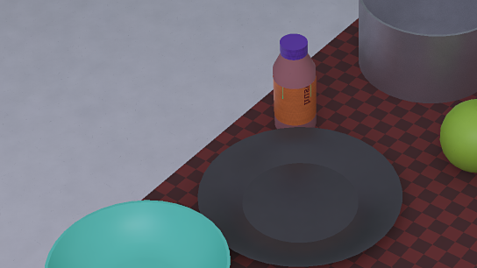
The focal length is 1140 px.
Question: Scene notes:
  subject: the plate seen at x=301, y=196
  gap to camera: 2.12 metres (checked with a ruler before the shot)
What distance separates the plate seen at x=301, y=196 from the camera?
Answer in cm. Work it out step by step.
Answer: Depth = 212.0 cm (your figure)
So the depth is 212.0 cm.
